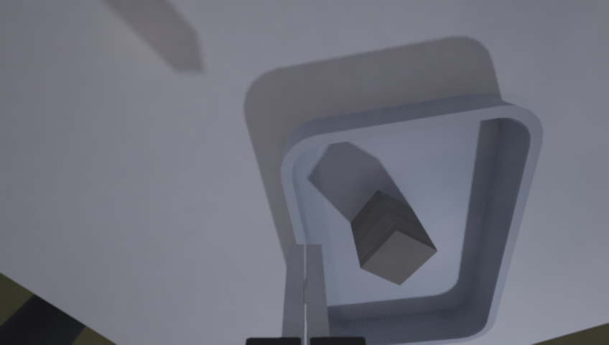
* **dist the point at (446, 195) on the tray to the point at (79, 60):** 283 mm.
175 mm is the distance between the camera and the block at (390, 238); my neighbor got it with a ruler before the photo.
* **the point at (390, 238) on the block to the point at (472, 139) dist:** 98 mm.
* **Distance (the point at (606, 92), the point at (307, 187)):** 218 mm.
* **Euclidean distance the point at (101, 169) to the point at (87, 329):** 1808 mm.
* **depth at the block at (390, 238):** 175 mm.
